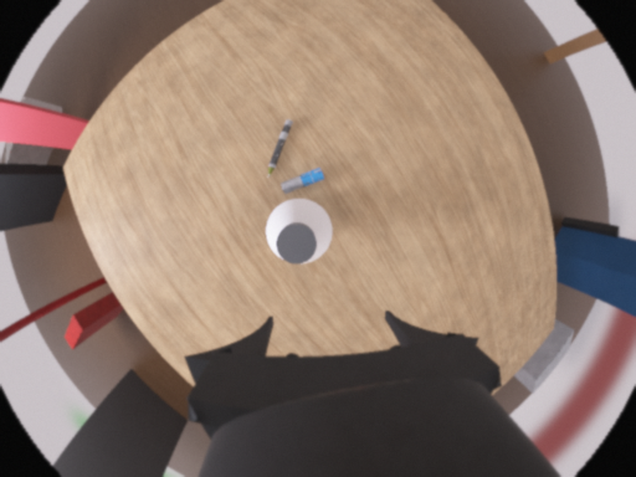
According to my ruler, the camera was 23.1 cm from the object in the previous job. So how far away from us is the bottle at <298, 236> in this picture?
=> 15.7 cm
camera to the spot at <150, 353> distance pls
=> 108.8 cm
